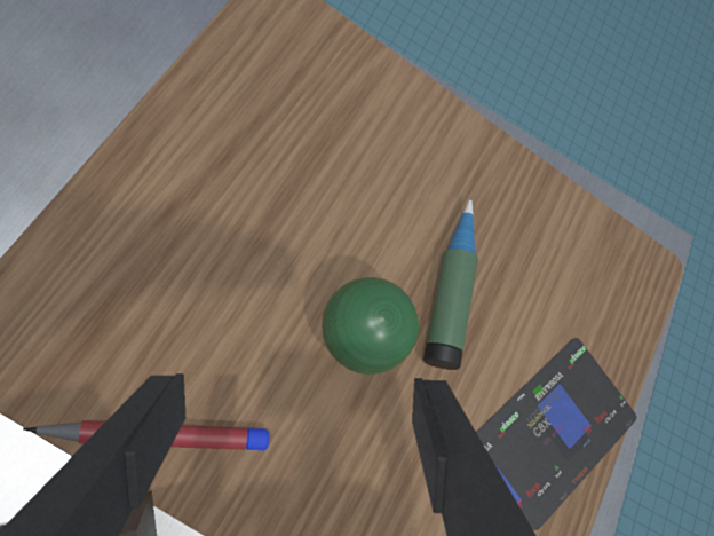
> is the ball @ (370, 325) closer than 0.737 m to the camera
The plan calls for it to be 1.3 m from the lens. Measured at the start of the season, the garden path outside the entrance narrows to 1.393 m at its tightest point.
Yes.
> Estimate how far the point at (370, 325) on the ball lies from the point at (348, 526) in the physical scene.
Roughly 0.092 m.
